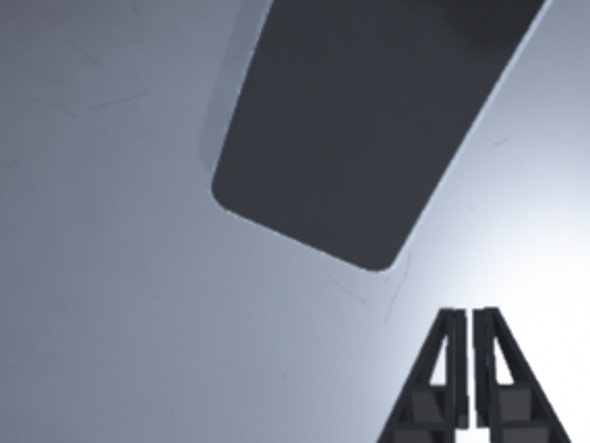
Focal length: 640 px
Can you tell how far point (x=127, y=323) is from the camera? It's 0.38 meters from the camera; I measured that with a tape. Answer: 0.38 meters.
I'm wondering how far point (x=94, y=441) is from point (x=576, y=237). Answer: It comes to 0.4 meters.
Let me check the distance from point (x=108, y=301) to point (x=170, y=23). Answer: 0.179 meters
